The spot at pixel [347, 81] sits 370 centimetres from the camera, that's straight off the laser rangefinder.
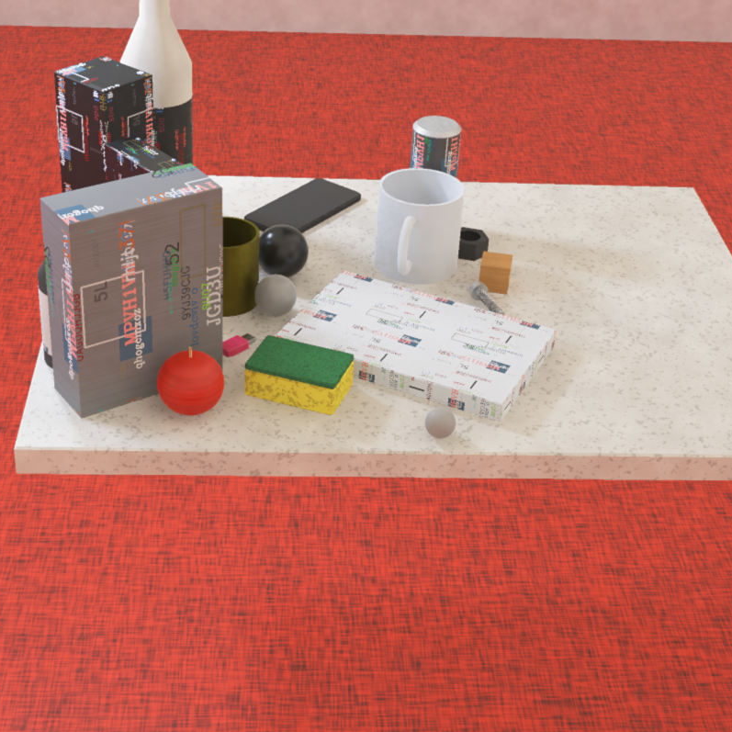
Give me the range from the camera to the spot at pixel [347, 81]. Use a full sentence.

In camera coordinates, the spot at pixel [347, 81] has a depth of 370 centimetres.

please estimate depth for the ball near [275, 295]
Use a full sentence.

The ball near [275, 295] is at a depth of 144 centimetres.

